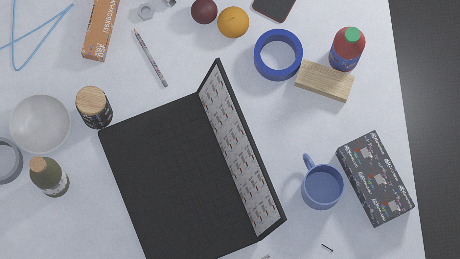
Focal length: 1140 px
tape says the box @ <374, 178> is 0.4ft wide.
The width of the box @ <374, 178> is 0.4ft.
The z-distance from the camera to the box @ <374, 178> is 9.8ft.
